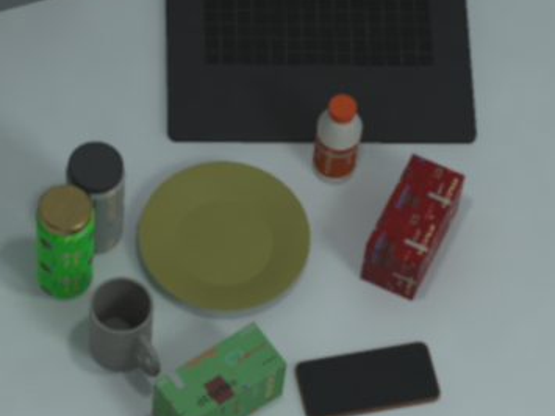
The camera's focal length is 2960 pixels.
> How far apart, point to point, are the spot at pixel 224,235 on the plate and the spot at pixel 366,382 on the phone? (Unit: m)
I'd say 0.24 metres.
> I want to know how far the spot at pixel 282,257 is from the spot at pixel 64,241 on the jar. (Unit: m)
My estimate is 0.27 metres.
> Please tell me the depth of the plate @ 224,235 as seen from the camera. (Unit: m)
It's roughly 3.3 metres from the lens.
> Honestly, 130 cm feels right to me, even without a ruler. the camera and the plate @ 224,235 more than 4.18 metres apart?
No
